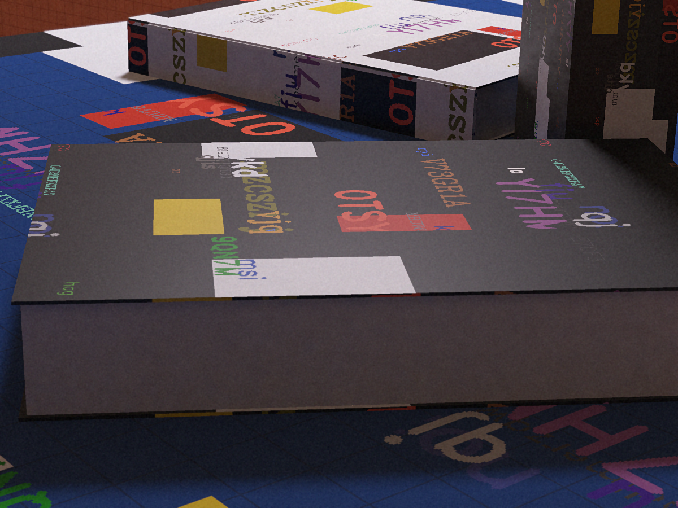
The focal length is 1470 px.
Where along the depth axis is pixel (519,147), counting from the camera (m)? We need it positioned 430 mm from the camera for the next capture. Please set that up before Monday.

Approximately 0.498 m.

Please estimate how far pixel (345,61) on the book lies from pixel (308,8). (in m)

Somewhere around 0.121 m.

